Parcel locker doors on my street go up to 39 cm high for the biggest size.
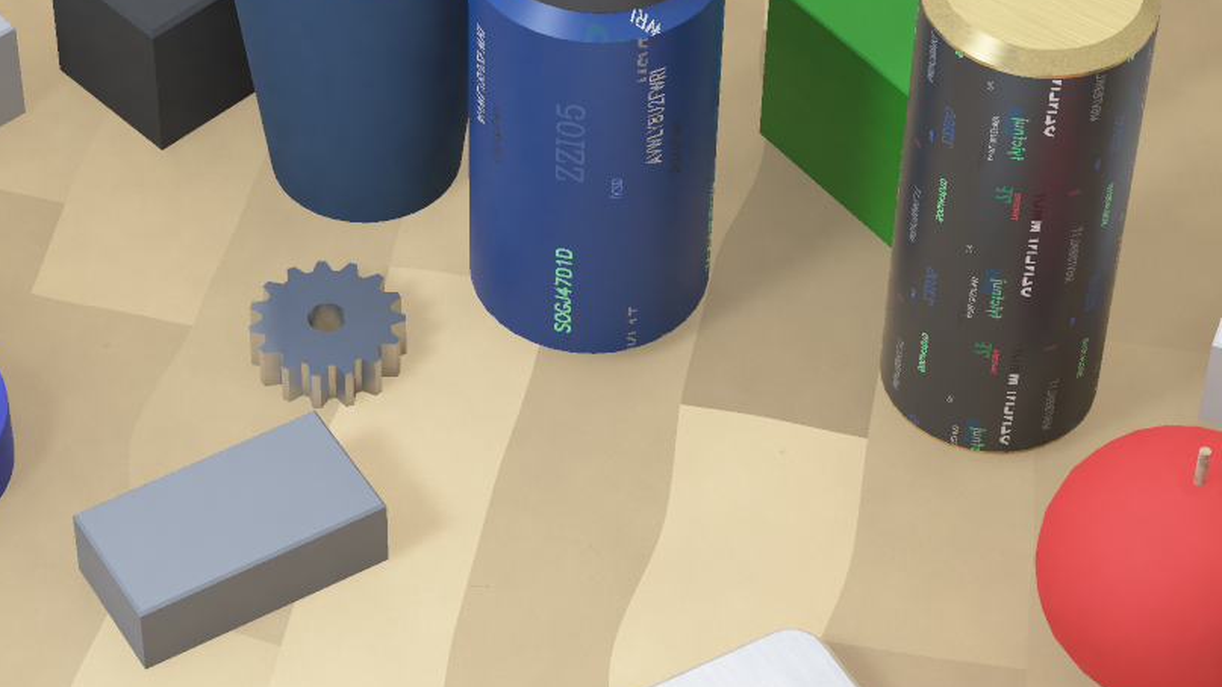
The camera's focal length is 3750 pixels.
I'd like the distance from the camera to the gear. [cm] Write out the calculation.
Physical size: about 3.9 cm
Endpoints: (249, 334), (405, 334)
Size in pixels = 405 - 249 = 156 px
Distance from the camera = focal length * physical size / size in pixels = 3750 * 3.9 / 156 = 93.8 cm
